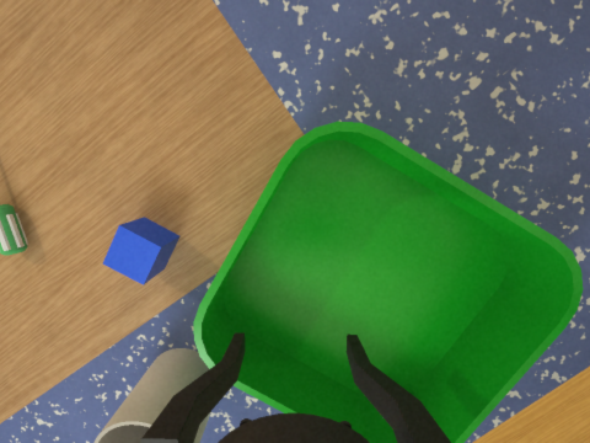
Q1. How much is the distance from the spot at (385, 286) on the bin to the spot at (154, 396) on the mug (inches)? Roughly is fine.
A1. 9 inches.

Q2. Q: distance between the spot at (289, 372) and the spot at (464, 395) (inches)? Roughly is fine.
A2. 6 inches.

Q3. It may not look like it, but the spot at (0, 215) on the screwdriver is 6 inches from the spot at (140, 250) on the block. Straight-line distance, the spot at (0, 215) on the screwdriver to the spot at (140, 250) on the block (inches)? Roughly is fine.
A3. 6 inches.

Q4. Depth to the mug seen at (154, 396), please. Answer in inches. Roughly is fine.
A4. 10 inches.

